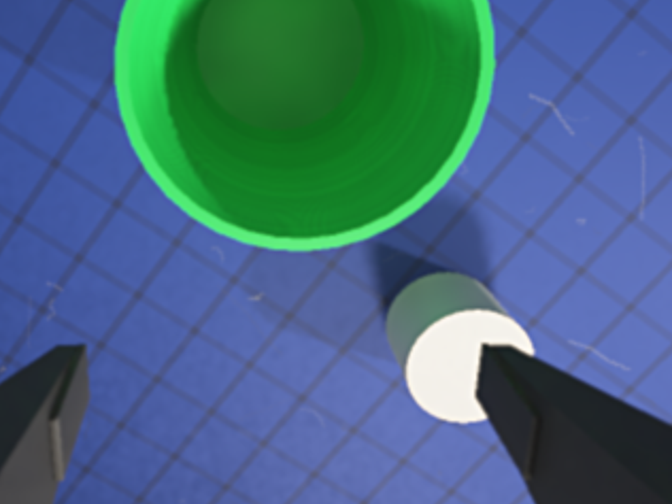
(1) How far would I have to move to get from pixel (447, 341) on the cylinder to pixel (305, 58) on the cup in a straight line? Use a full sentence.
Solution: The distance from pixel (447, 341) on the cylinder to pixel (305, 58) on the cup is 0.111 m.
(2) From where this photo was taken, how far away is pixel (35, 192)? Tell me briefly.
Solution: Pixel (35, 192) sits 0.226 m from the camera.
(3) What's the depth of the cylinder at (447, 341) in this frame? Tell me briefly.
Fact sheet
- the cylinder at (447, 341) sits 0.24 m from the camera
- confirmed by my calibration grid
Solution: The depth at the cylinder at (447, 341) is 0.24 m.
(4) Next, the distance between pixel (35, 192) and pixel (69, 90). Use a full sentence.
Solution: The segment joining pixel (35, 192) and pixel (69, 90) has a length of 0.041 m.
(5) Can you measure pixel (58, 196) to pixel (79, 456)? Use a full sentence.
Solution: In the real scene, pixel (58, 196) and pixel (79, 456) are separated by 0.115 m, point to point.
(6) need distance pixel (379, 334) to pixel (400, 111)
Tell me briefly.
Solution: Pixel (379, 334) and pixel (400, 111) are 0.108 m apart.
